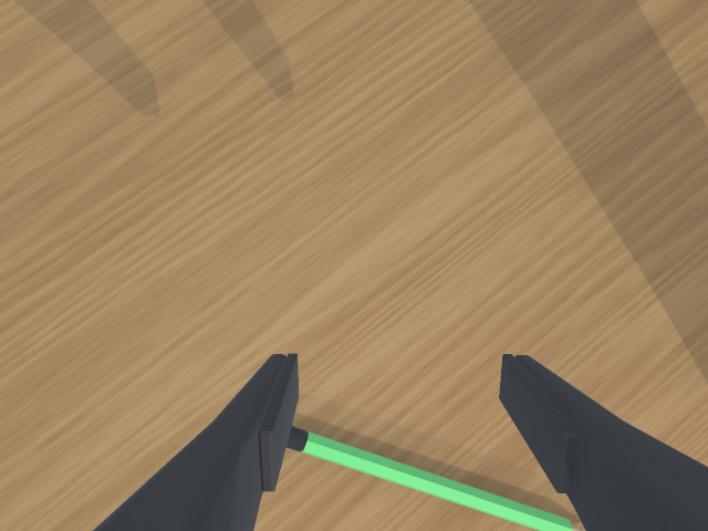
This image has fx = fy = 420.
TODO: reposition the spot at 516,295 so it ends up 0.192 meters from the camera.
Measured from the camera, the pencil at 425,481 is 0.17 meters away.
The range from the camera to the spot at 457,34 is 0.182 meters.
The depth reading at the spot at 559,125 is 0.187 meters.
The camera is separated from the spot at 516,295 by 0.184 meters.
